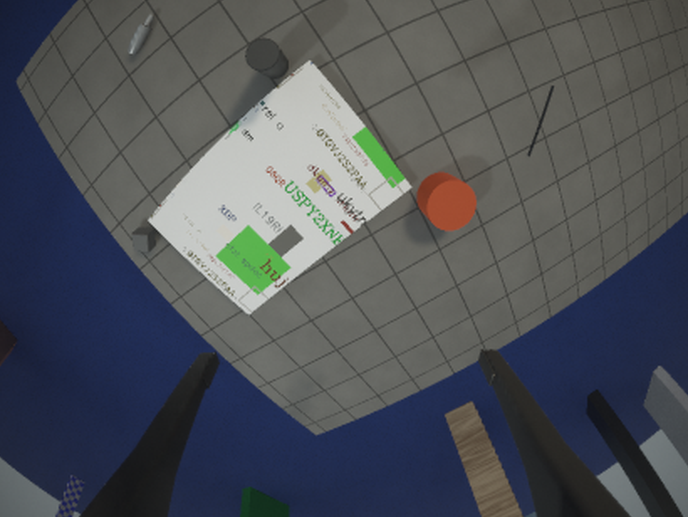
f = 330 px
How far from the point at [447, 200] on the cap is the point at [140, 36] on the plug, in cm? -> 28.6 cm
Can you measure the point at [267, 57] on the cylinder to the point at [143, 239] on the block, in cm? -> 18.9 cm
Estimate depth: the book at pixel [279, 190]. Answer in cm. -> 26 cm
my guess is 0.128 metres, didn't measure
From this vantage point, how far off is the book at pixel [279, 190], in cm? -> 26 cm
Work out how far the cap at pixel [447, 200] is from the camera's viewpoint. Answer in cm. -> 25.2 cm
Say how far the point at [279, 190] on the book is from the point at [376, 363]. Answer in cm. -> 22.2 cm
